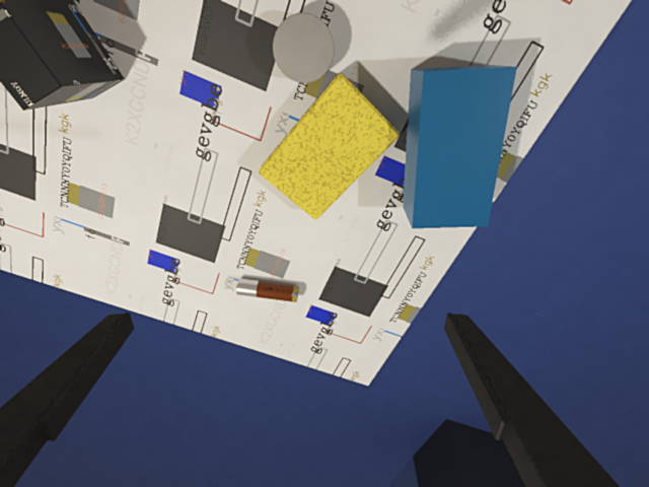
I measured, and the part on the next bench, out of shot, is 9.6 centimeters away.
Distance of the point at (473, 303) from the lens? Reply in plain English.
It's 121.9 centimeters away.

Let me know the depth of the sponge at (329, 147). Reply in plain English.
Around 29 centimeters.

